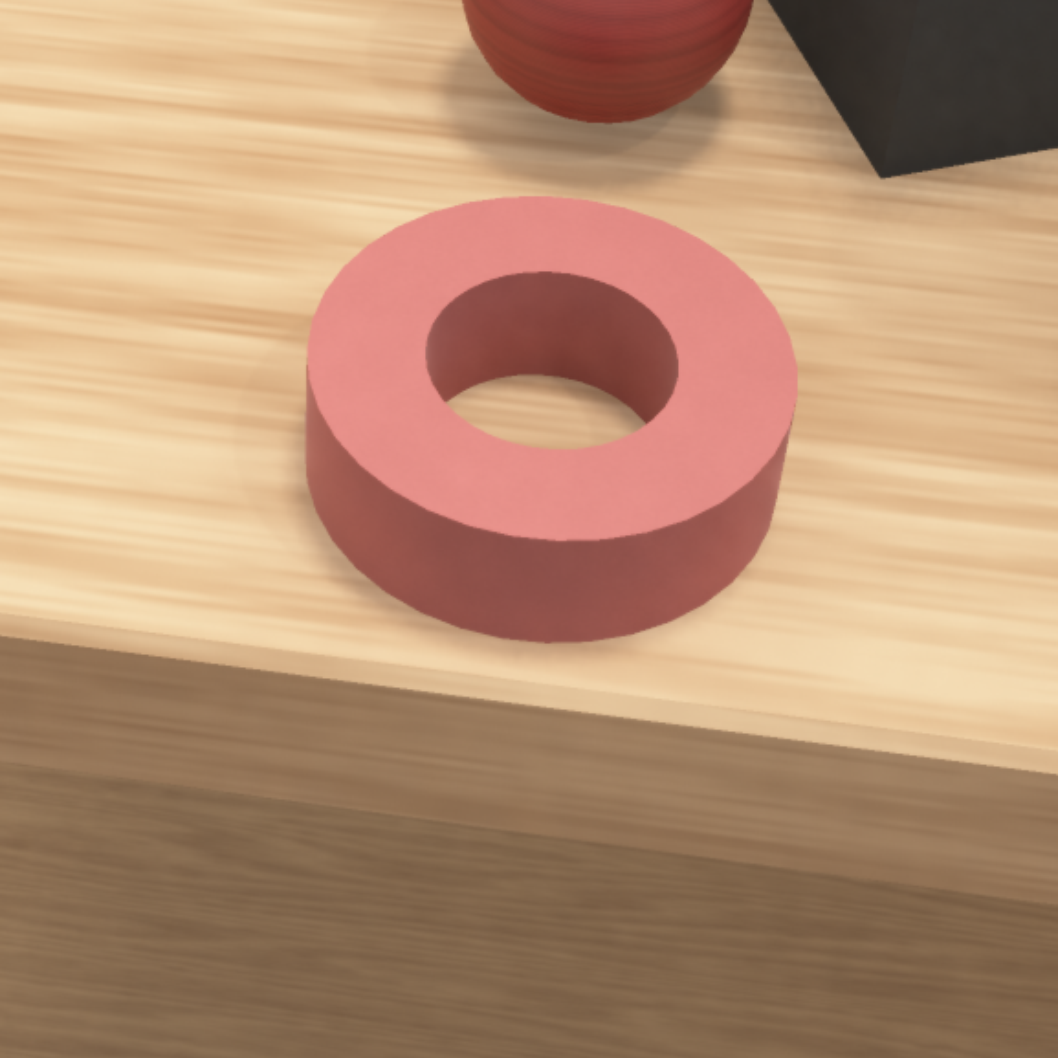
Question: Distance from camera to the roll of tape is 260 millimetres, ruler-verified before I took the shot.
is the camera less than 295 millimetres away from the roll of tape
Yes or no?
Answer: Yes.

